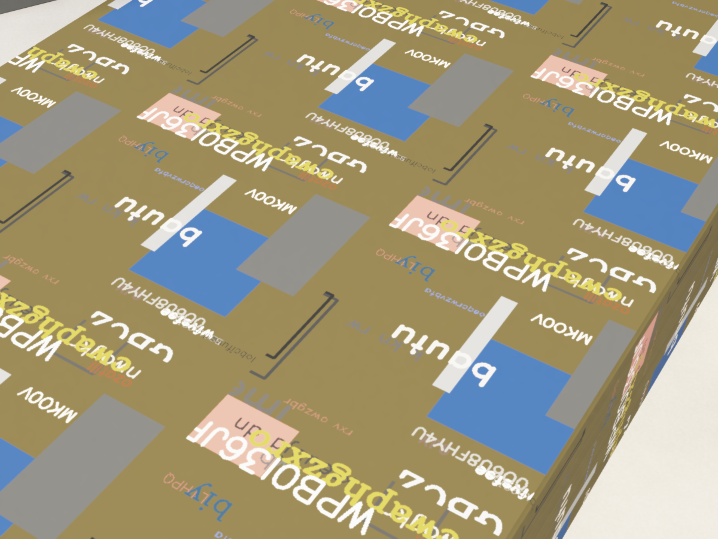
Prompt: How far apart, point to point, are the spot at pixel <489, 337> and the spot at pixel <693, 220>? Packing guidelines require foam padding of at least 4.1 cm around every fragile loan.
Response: 6.6 cm

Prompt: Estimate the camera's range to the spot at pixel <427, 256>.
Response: 26.5 cm

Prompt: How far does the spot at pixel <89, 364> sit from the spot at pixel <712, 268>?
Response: 17.5 cm

